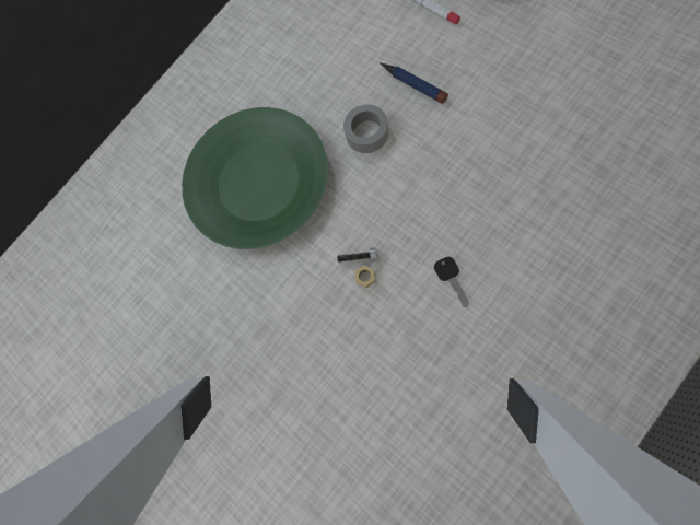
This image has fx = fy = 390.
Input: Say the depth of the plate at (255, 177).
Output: Around 17.9 inches.
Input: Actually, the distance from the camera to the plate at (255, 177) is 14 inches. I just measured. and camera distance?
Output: 14 inches.
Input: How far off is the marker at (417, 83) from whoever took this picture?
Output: Around 13.6 inches.
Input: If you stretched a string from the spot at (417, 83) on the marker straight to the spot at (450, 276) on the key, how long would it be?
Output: Around 6.8 inches.
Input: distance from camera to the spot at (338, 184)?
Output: Around 13.6 inches.
